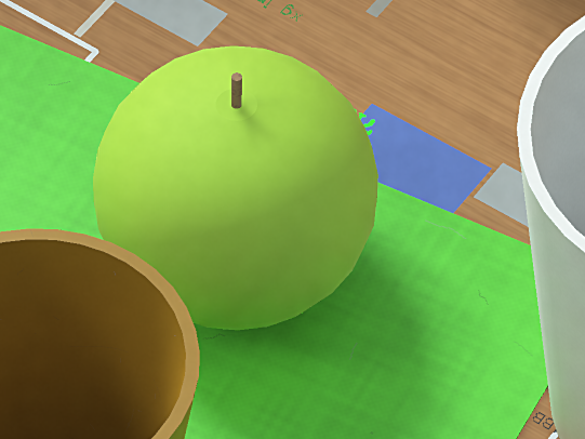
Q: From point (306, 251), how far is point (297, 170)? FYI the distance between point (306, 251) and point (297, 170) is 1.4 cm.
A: 1.4 cm
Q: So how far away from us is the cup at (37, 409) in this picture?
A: ~72.3 cm
